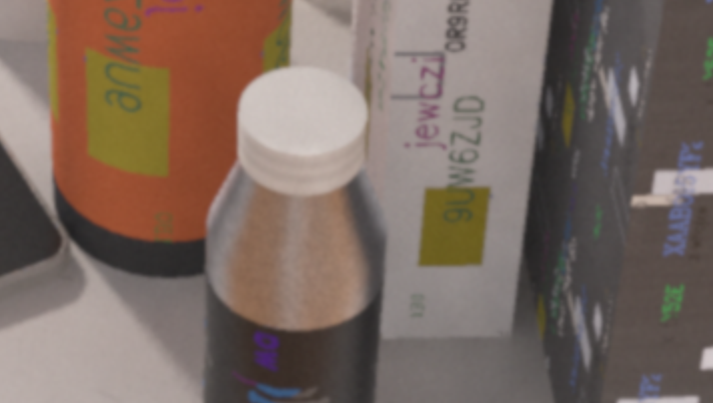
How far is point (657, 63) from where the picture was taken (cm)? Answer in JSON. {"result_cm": 65.9}
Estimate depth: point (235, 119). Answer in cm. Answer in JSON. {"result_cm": 79.6}
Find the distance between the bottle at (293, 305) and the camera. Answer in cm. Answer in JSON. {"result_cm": 71.2}
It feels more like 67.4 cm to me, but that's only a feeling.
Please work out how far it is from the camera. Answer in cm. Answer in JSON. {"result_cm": 71.2}
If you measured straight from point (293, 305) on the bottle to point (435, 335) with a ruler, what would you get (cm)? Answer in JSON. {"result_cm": 11.5}
